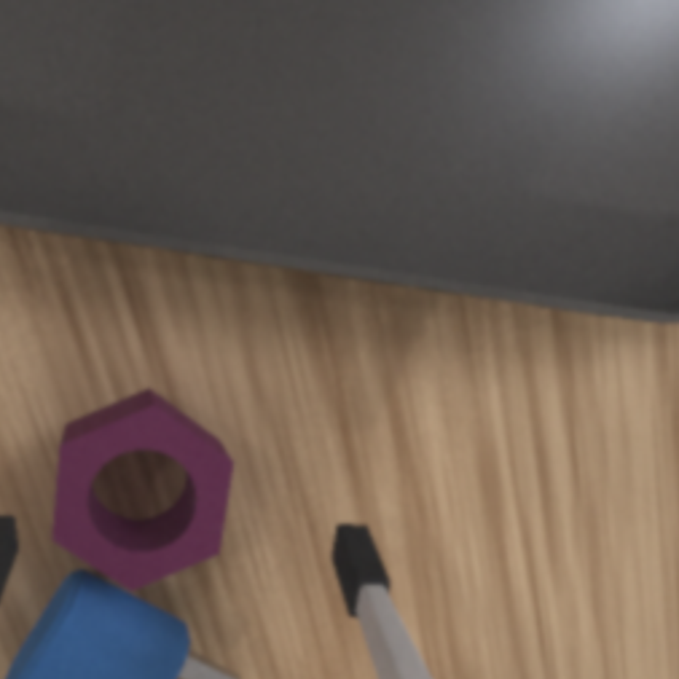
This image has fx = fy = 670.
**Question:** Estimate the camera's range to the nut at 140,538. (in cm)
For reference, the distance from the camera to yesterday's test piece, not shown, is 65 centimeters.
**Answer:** The camera is separated from the nut at 140,538 by 15 centimeters.

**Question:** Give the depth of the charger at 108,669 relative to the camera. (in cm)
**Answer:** Seen from the camera, the charger at 108,669 lies at a depth of 14 centimeters.

